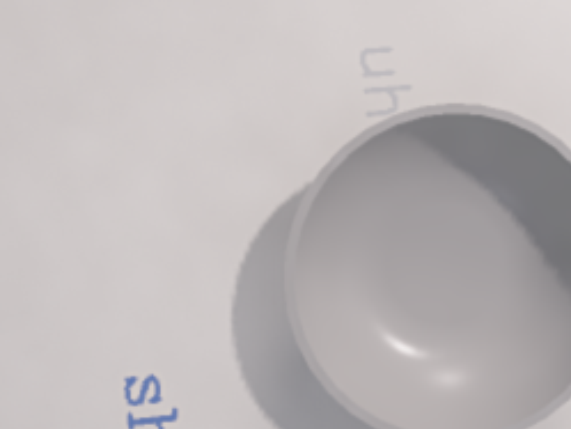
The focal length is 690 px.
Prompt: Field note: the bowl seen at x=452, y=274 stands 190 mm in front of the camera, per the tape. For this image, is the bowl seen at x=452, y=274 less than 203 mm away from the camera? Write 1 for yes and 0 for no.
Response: 1

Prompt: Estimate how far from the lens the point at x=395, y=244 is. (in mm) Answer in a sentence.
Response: The point at x=395, y=244 has a depth from the camera of 191 mm.

